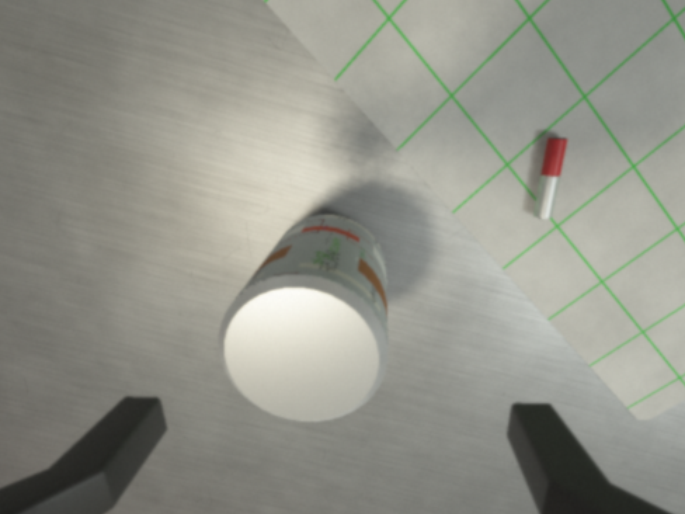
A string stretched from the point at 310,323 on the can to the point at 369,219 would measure 113 millimeters.
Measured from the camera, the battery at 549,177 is 238 millimeters away.
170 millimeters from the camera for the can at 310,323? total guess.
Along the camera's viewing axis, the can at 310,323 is 169 millimeters out.
